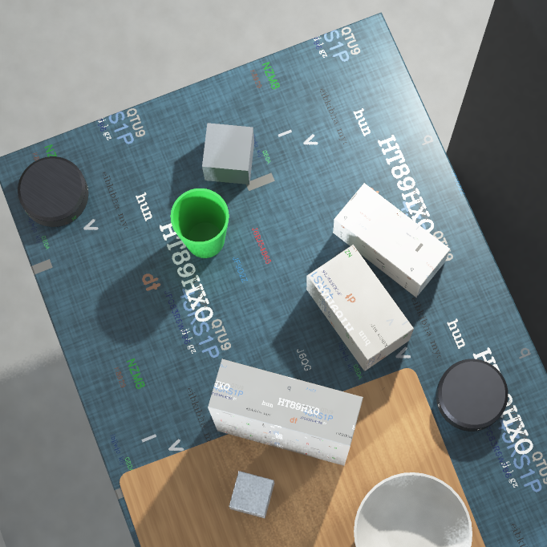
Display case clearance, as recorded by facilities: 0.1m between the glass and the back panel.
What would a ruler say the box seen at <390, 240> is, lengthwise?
close to 0.14m

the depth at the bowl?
Its depth is about 1.71m.

